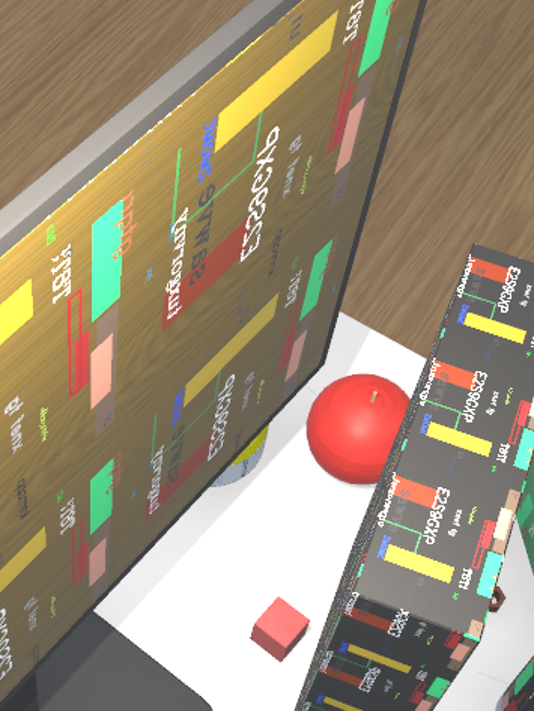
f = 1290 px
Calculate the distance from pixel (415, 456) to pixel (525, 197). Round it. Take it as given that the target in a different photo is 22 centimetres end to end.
155 centimetres
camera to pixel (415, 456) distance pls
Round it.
56 centimetres
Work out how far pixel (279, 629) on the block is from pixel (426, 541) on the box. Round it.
31 centimetres
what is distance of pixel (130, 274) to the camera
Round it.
48 centimetres
